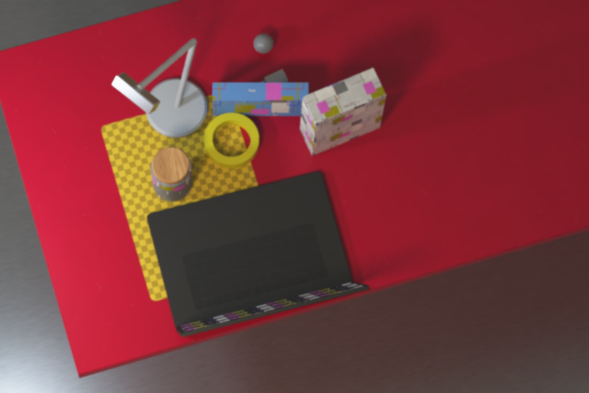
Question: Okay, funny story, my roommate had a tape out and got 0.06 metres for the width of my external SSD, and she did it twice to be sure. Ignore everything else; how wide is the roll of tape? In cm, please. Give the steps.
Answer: Depth ≈ 419.3 cm
Edge pixels: (204, 140), (258, 140)
Span in pixels = 258 - 204 = 54 px
Focal length ≈ 2130 px
Real span = depth × span in pixels / focal length = 419.3 × 54 / 2130 = 10.6 cm
